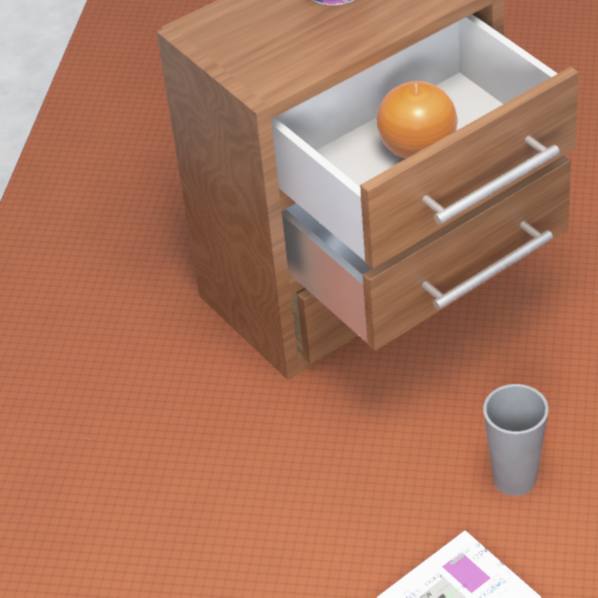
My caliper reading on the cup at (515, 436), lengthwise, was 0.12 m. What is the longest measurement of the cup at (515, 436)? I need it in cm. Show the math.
Physical span = 12.0 cm, as given
There's nothing to calculate: the length is 12.0 cm.
